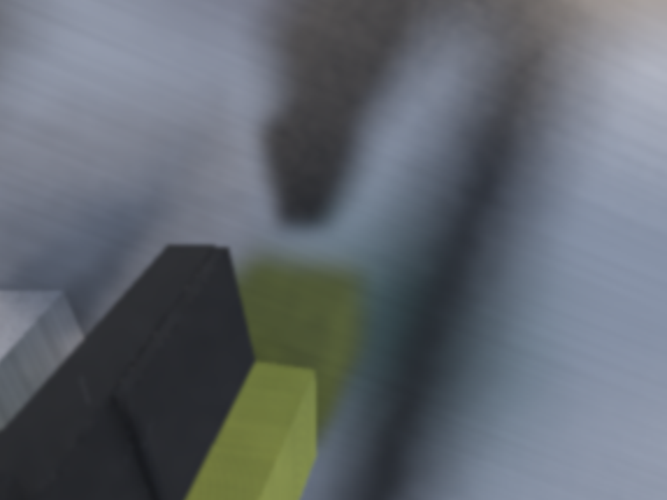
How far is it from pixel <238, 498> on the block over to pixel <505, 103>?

About 7.7 cm.

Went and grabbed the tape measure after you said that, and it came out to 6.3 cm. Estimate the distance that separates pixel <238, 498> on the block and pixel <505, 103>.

6.3 cm.

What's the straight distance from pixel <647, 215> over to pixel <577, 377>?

About 3.2 cm.

